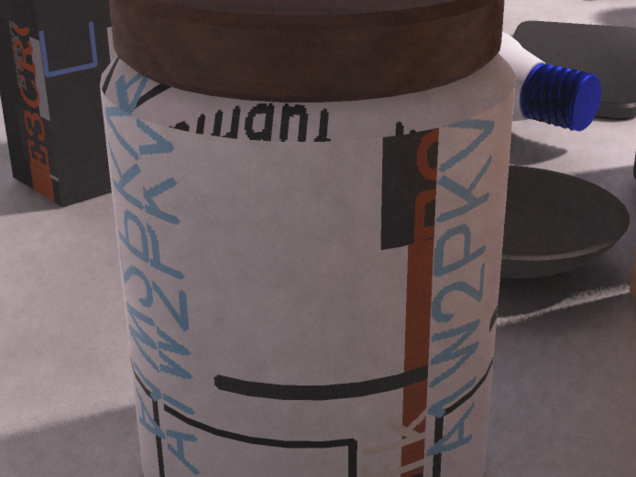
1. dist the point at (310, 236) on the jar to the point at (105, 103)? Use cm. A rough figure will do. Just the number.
5
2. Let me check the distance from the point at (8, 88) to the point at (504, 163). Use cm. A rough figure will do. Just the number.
25
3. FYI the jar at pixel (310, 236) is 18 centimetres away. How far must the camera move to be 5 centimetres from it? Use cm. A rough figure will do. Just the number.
13
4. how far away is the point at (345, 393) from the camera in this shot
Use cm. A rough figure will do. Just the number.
20
